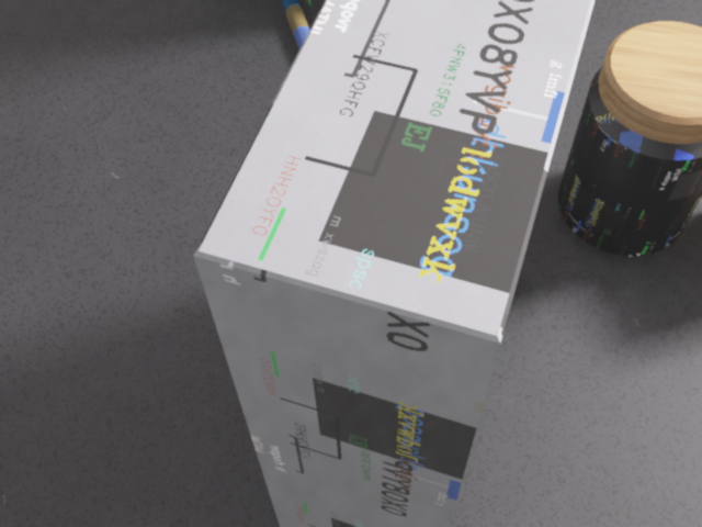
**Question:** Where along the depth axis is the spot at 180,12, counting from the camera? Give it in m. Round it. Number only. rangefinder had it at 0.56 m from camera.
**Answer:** 0.56

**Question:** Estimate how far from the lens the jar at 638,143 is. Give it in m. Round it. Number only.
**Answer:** 0.38

